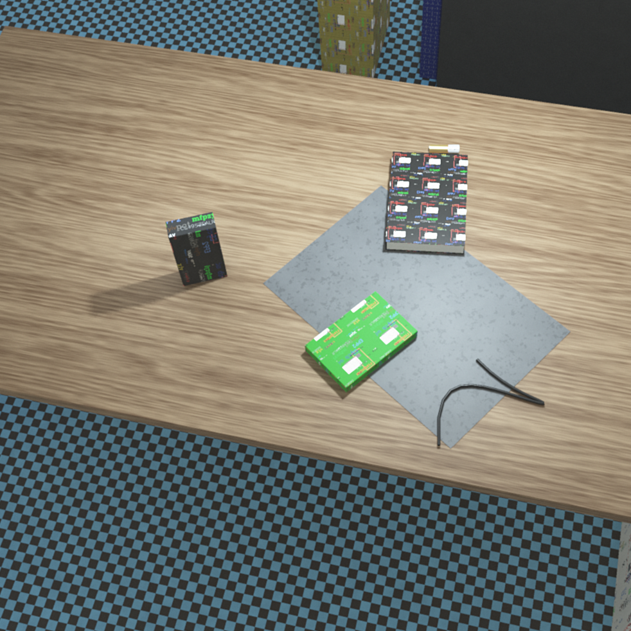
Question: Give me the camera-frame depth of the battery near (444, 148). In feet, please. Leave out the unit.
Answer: 7

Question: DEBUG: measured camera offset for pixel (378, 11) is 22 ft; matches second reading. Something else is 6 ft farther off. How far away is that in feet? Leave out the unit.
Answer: 28

